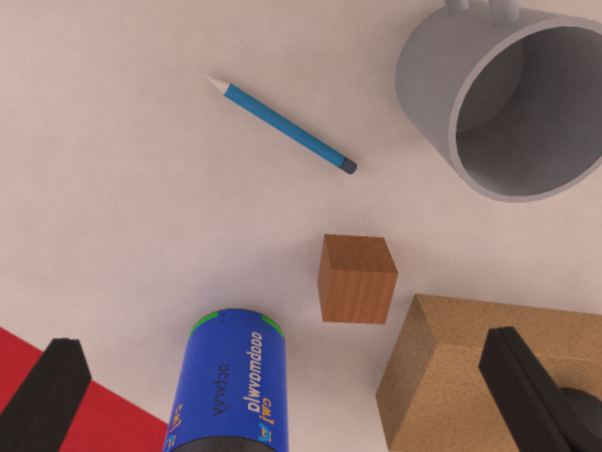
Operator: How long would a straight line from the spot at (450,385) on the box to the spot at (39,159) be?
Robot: 29.8 cm
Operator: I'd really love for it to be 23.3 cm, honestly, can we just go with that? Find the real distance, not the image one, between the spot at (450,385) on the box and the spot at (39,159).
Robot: 29.8 cm
